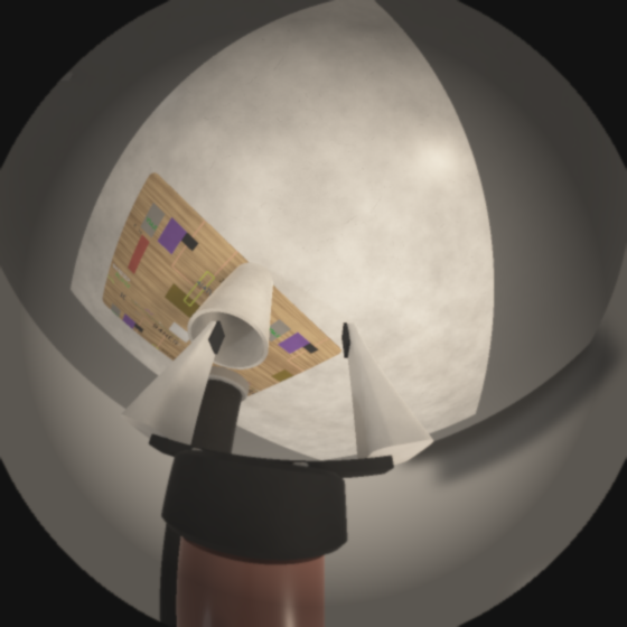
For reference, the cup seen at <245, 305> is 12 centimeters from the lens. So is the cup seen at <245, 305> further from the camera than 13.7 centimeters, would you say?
No.
